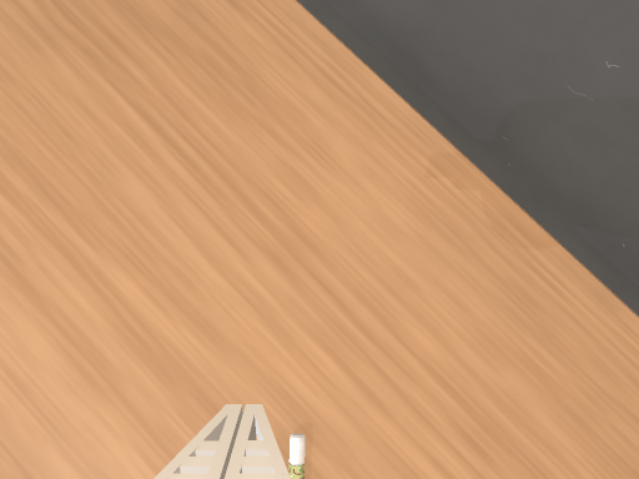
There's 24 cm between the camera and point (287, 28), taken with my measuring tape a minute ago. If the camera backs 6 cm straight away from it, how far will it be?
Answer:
30 cm.
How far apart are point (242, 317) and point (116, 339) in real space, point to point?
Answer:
~5.4 cm.
